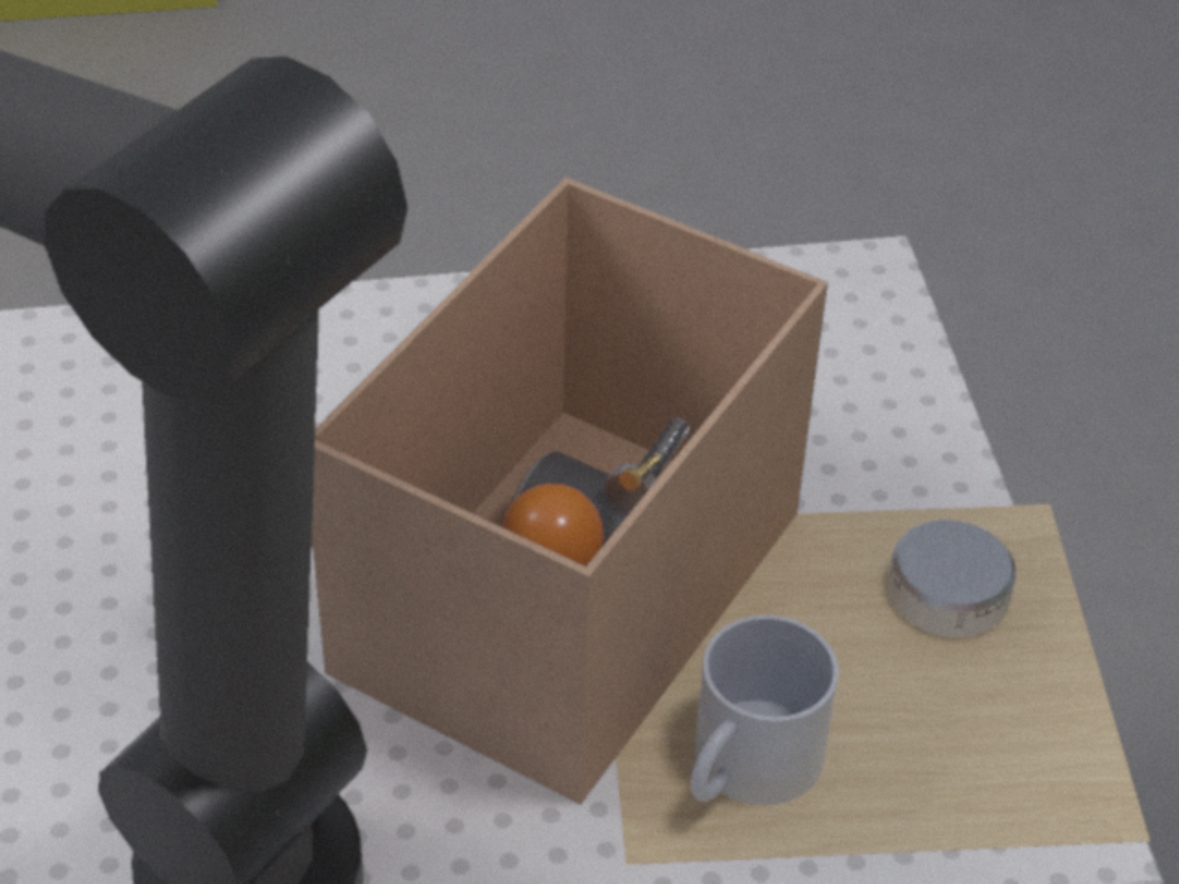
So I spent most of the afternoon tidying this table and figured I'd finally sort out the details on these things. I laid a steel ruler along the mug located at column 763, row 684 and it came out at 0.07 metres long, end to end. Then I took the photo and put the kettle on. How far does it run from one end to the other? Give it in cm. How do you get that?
Actual size = 7.0 cm (your figure)
Answer: 7.0 cm
